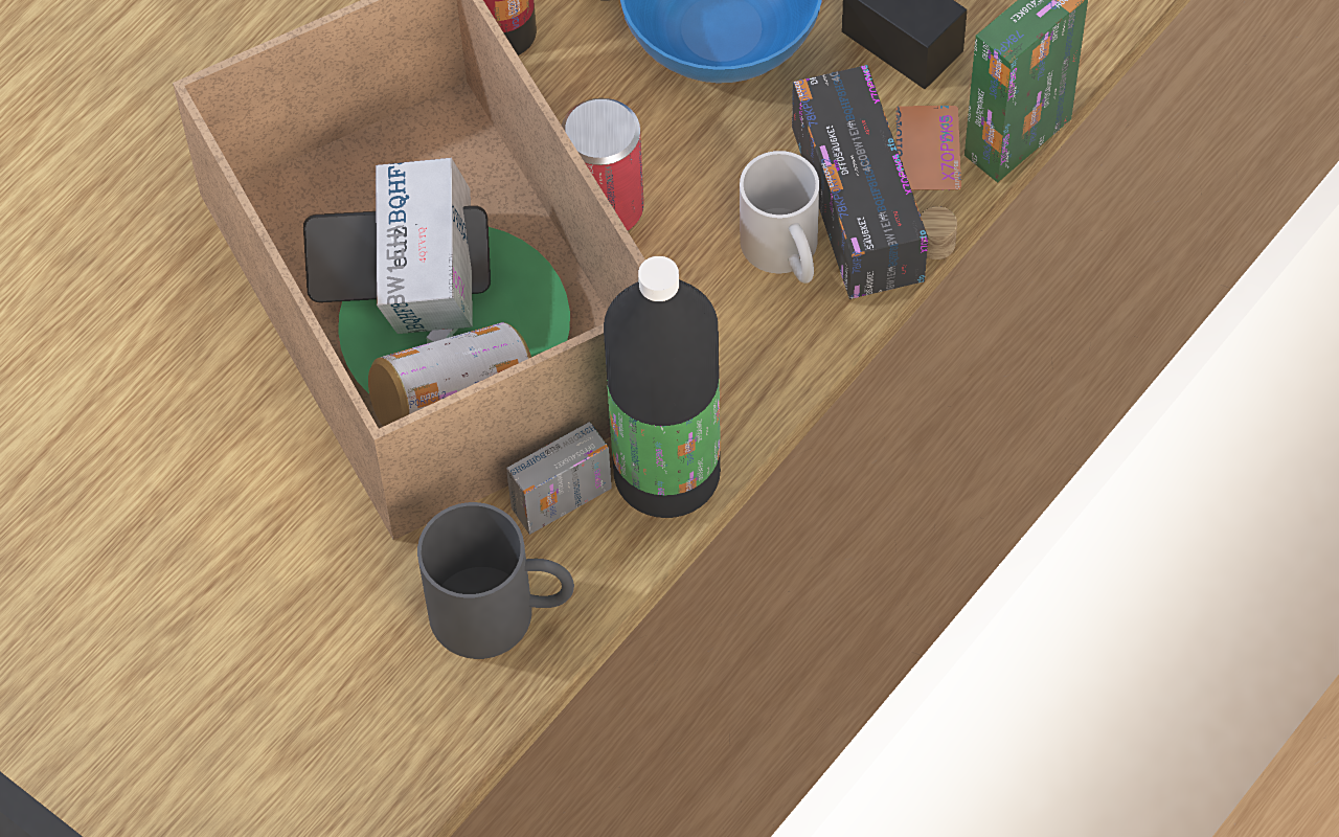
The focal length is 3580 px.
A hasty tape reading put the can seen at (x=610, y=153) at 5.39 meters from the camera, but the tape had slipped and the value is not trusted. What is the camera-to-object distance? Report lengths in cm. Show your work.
True span ≈ 4.7 cm
Endpoints: (592, 173), (640, 144)
Apparent span = √((640 - 592)² + (173 - 144)²) = 56 px
Depth = focal length × true span / apparent span = 3580 × 4.7 / 56 = 300.5 cm
